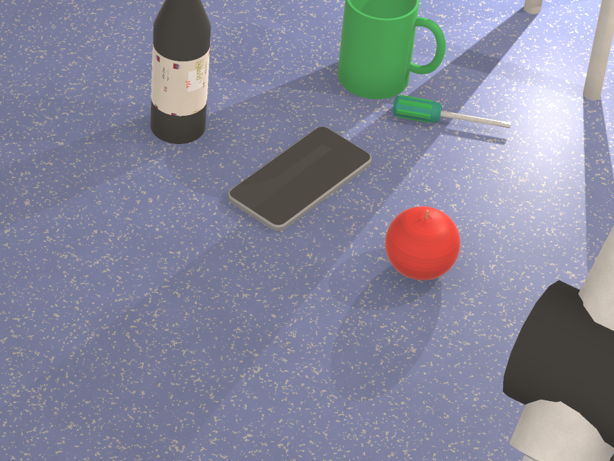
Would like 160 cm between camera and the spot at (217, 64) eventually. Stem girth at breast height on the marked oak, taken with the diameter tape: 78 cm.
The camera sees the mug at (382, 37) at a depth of 246 cm.
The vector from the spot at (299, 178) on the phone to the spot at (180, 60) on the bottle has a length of 18 cm.
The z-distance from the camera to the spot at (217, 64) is 254 cm.
